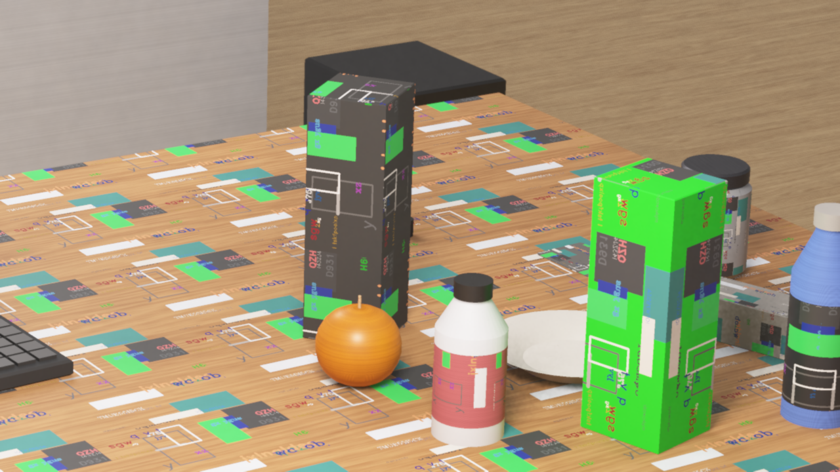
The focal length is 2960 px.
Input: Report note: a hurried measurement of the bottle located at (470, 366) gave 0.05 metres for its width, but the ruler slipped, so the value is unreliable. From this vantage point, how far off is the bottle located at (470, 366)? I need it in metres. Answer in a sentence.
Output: I'd estimate 2.22 metres.
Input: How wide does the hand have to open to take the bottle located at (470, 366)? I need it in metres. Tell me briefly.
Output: Just about 0.06 metres.
